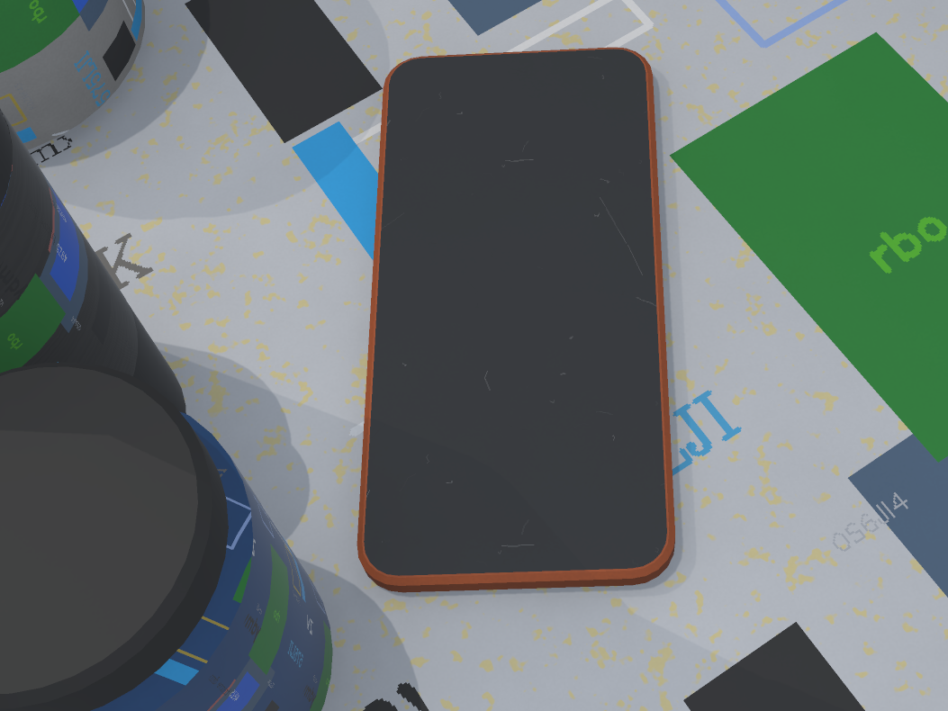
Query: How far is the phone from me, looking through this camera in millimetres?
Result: 379 millimeters
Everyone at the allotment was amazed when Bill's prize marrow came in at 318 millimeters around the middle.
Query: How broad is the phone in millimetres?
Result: 76 millimeters
